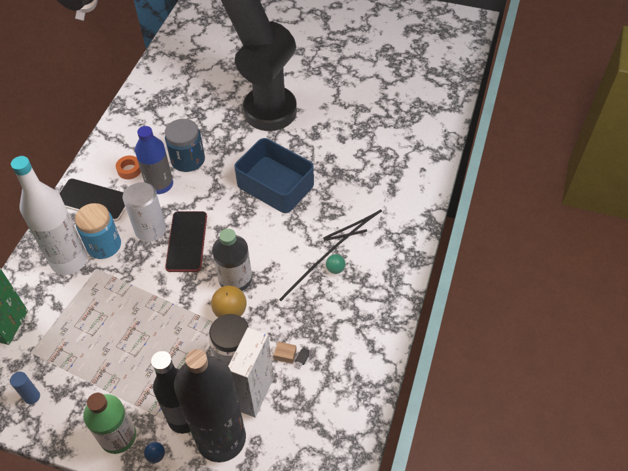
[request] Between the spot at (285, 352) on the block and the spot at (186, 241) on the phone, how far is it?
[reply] About 0.34 m.
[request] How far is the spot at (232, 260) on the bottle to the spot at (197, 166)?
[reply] About 0.34 m.
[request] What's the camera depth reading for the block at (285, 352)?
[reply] About 1.38 m.
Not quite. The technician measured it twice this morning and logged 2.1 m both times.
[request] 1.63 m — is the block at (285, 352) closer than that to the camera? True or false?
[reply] False.
